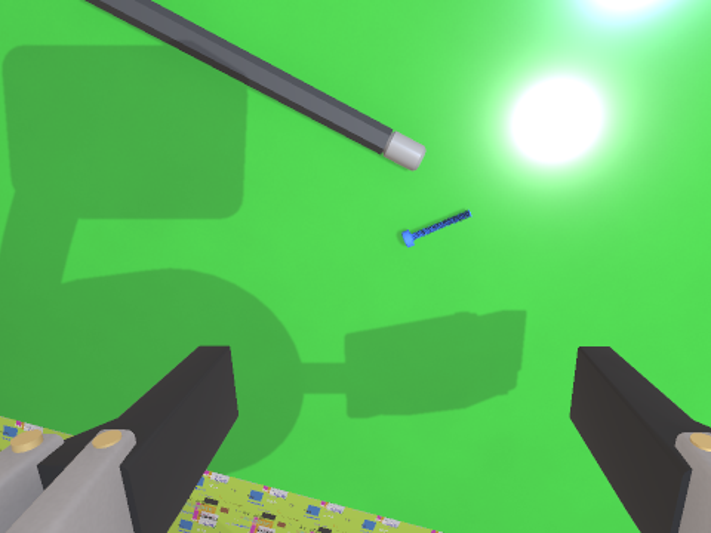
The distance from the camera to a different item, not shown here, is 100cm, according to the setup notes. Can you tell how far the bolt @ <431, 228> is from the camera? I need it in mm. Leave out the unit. 141
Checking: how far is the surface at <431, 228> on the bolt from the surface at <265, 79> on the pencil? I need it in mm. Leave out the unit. 68
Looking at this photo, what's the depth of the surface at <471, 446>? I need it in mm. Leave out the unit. 169
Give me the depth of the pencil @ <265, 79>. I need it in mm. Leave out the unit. 128
